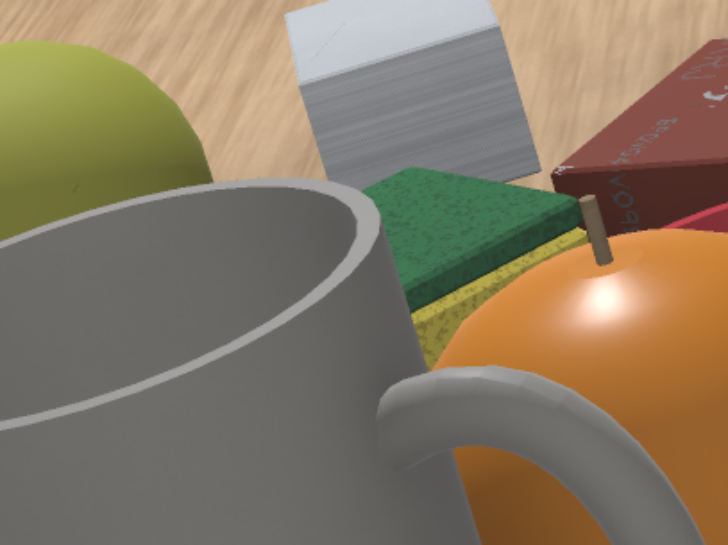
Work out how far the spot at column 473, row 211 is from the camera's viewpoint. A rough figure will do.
Approx. 70 centimetres.

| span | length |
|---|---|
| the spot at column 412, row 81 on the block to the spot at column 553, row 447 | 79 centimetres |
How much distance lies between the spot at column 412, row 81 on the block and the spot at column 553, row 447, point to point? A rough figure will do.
79 centimetres.

